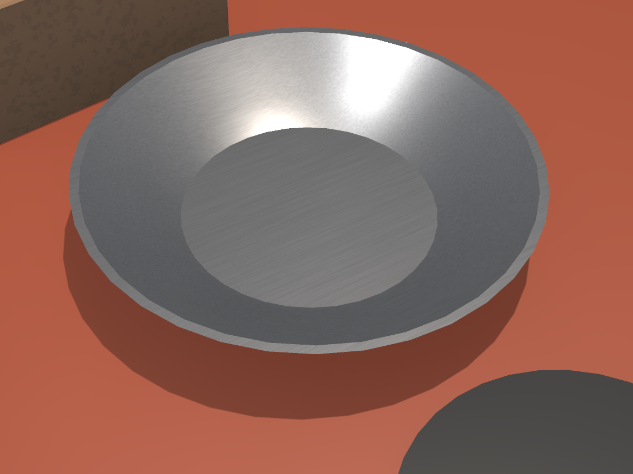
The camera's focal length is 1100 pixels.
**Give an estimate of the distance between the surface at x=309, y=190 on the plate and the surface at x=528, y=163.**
7.3 centimeters

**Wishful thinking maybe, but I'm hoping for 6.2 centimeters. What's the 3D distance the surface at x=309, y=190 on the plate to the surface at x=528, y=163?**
7.3 centimeters

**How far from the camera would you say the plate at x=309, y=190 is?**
36.9 centimeters

